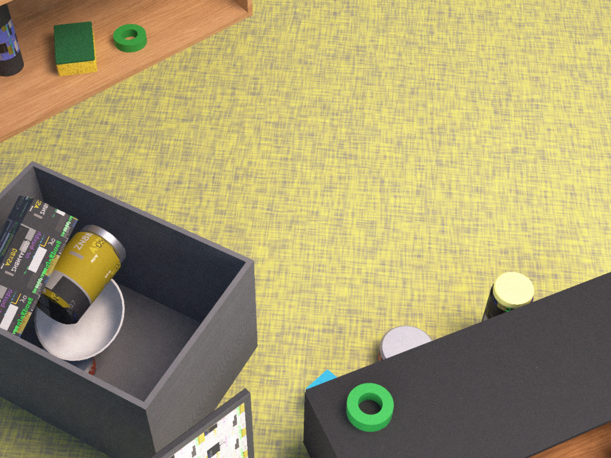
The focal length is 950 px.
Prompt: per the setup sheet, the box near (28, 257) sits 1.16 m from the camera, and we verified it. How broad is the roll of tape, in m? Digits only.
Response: 0.06

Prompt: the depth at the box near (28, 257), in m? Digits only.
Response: 1.16

